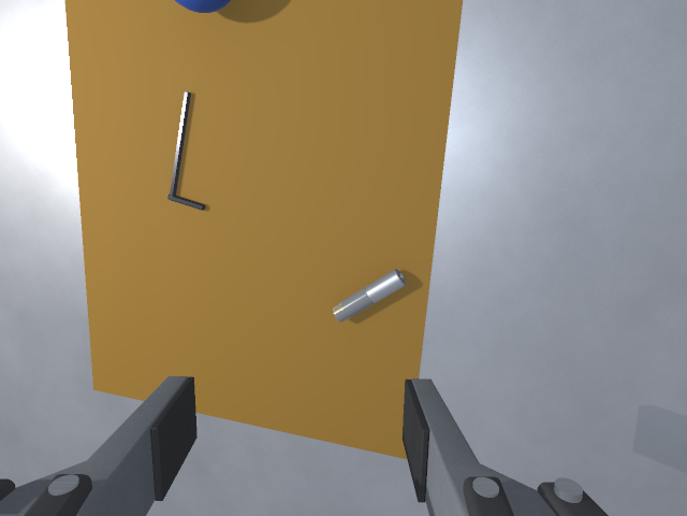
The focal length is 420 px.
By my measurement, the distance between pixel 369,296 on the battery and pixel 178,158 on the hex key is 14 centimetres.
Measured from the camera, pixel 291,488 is 28.5 centimetres away.
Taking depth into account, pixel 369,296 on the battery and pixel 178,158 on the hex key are 14 centimetres apart.
